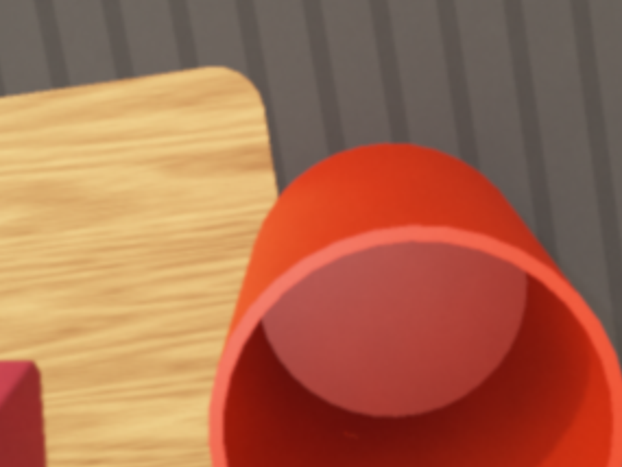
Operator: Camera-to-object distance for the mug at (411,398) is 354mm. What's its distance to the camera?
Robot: 354mm
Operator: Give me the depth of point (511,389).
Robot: roughly 328mm
